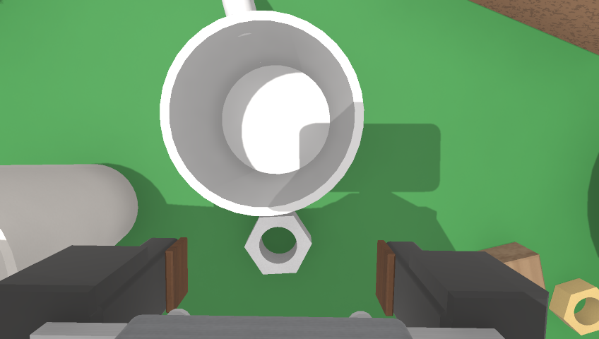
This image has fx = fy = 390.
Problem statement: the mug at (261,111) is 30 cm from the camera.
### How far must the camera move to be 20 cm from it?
10 cm

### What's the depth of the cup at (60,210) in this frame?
20 cm

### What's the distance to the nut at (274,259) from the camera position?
30.3 cm

